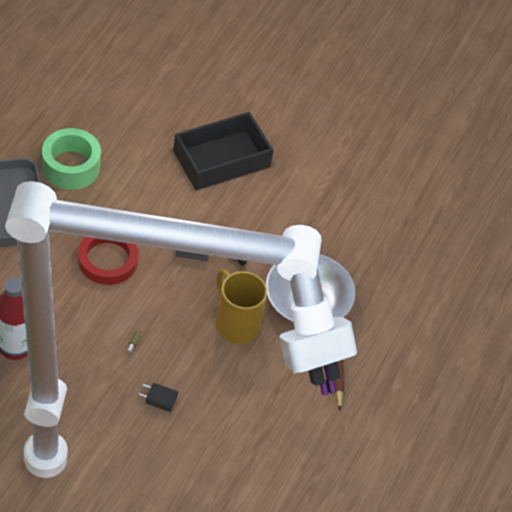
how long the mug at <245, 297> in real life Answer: Around 0.12 m
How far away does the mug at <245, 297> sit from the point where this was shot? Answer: Around 2.54 m
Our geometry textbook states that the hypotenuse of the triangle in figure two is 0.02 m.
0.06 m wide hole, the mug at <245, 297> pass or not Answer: No
